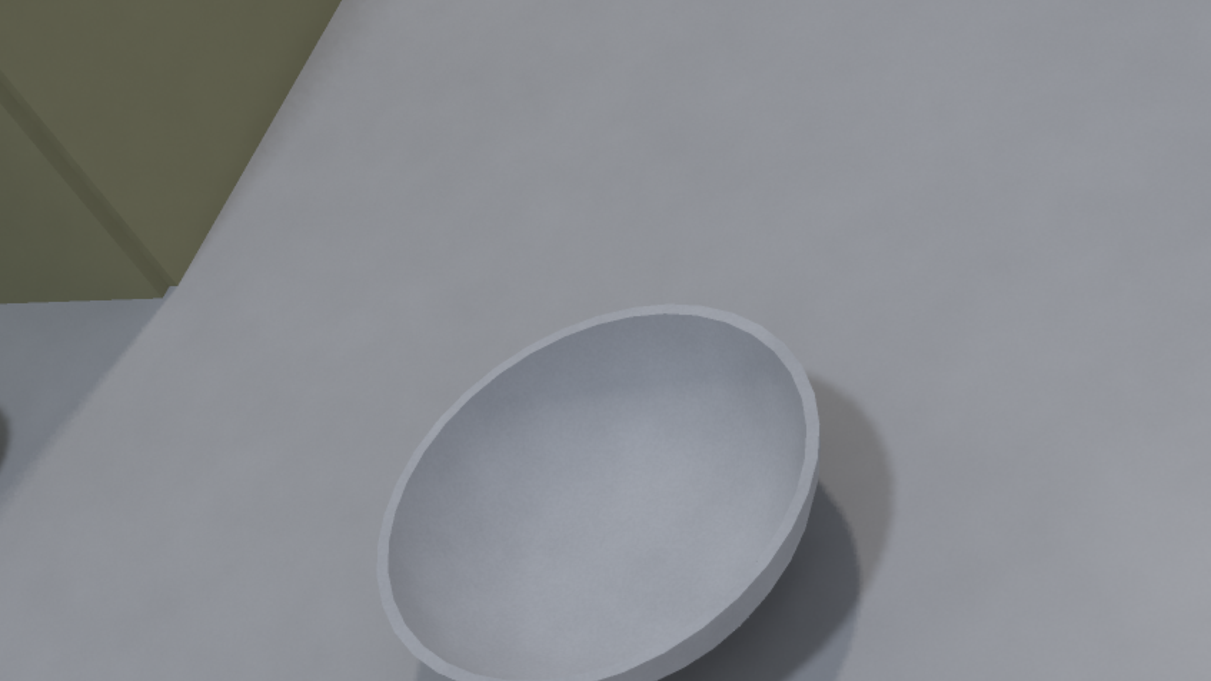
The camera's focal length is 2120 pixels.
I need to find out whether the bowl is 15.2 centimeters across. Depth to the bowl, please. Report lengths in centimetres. About 51.6 centimeters.
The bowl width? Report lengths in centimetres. About 10.8 centimeters.
